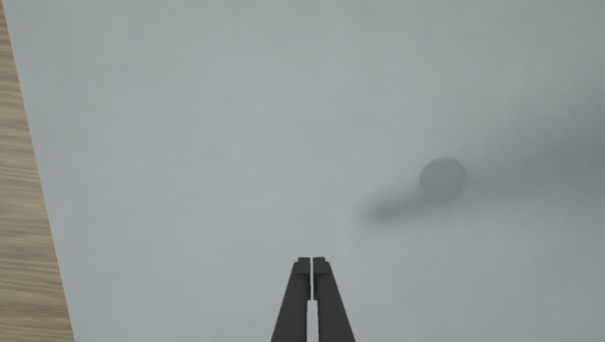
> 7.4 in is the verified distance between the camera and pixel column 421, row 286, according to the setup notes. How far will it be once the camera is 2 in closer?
5.4 in
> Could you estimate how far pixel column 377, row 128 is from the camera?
6.6 in
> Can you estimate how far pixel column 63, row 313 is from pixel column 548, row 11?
10.7 in
